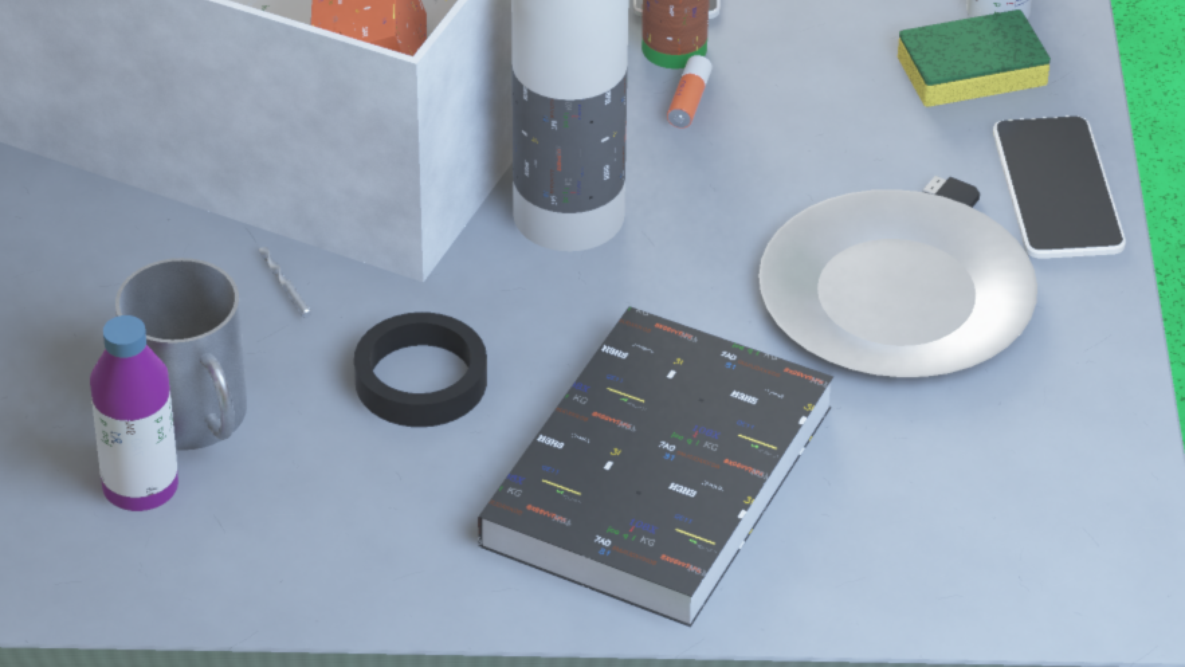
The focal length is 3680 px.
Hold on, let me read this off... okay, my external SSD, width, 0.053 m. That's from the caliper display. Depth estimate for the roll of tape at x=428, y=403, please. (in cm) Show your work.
Physical size ≈ 9.8 cm
Endpoints: (354, 369), (486, 369)
Size in the image = 486 - 354 = 132 px
Distance = focal length × physical size / size in the image = 3680 × 9.8 / 132 = 273.2 cm
